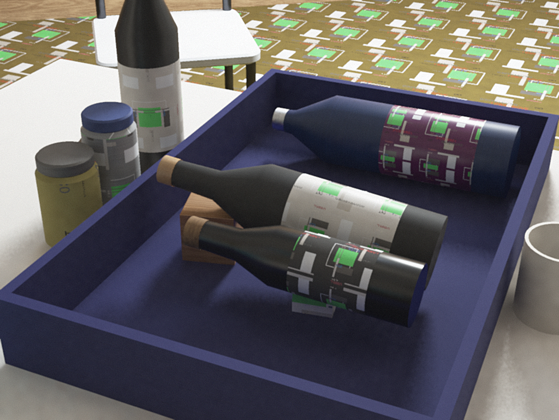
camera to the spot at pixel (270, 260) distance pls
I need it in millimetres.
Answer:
768 mm
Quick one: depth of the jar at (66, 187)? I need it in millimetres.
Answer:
882 mm
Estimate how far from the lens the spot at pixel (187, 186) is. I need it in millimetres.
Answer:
882 mm
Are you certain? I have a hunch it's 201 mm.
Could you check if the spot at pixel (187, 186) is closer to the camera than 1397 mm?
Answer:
yes
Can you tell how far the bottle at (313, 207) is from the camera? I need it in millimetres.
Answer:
820 mm
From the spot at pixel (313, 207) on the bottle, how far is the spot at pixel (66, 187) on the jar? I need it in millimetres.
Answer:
264 mm
